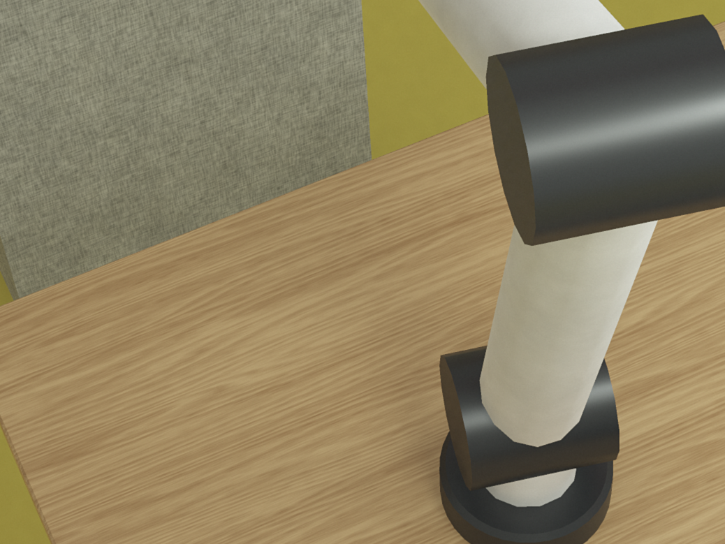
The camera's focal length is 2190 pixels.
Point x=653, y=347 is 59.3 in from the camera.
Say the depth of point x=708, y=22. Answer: about 37.1 in
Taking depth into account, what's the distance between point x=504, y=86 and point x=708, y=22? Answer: about 3.7 in
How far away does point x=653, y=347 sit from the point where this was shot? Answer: 59.3 in
